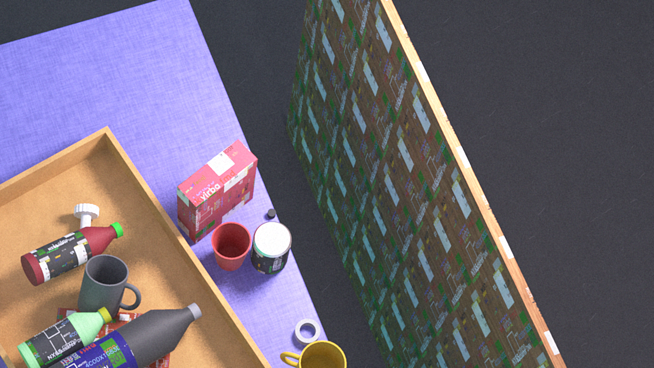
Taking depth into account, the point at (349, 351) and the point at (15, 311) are 1.21 meters apart.
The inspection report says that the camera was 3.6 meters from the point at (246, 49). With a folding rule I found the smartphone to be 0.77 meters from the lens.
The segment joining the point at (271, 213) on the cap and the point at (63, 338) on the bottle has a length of 0.49 meters.
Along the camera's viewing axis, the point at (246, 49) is 3.6 meters out.
